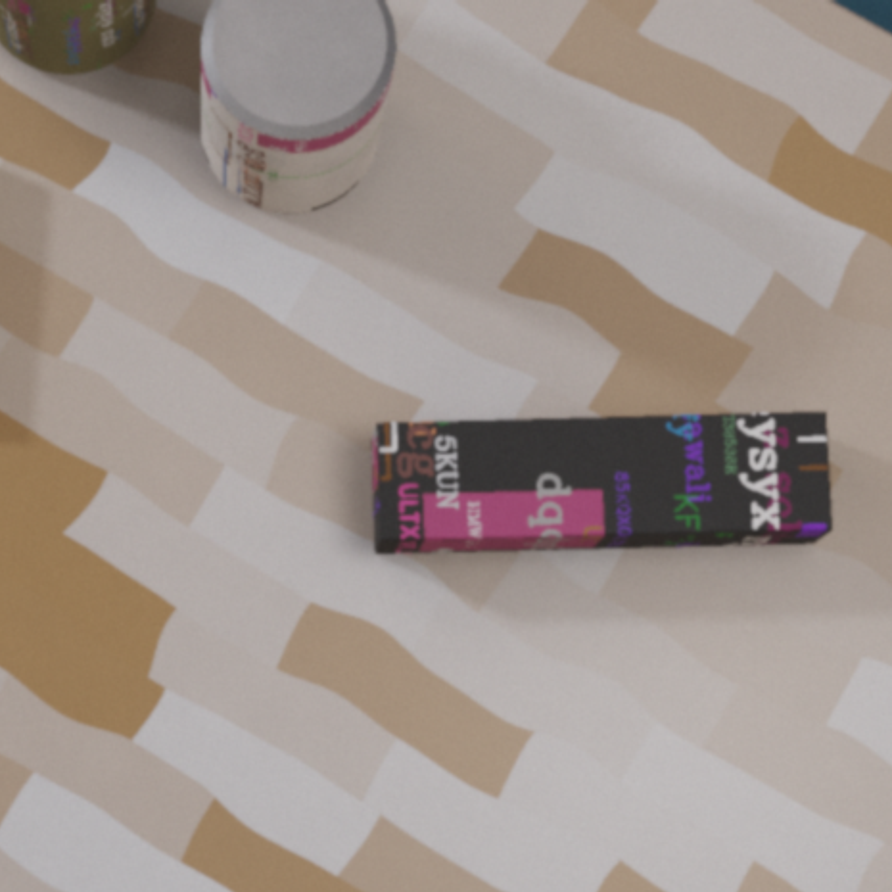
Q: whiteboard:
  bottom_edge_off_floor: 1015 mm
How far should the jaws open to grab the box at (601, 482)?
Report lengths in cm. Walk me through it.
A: Distance from the camera ~ 108.7 cm
Edge pixels: (599, 416), (603, 547)
Apparent size = sqrt((603 - 599)**2 + (547 - 416)**2) = 131 px
Focal length ~ 2750 px
Physical size = distance from the camera * apparent size / focal length = 108.7 * 131 / 2750 = 5.2 cm
